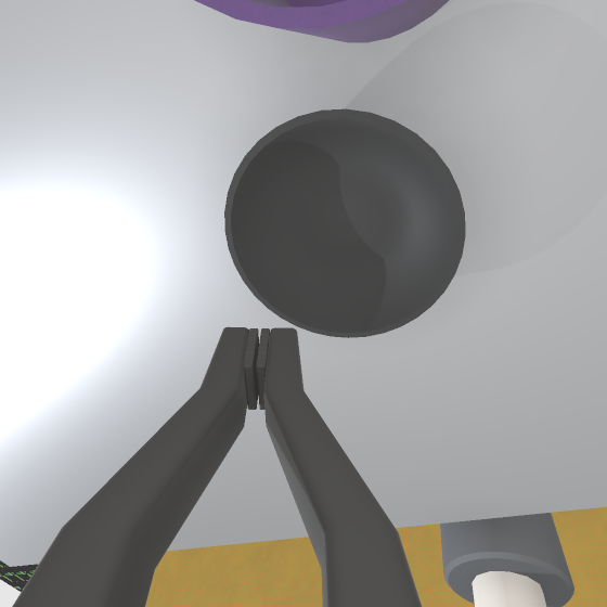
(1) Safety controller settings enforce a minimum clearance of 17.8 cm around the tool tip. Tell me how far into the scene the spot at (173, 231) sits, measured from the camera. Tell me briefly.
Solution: Estimated at 21 cm.
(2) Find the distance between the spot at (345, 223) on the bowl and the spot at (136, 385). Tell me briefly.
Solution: roughly 21 cm
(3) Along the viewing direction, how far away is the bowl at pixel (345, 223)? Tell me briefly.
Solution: 18.2 cm.
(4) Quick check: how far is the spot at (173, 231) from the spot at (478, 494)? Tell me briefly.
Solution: The distance is about 26.9 cm.
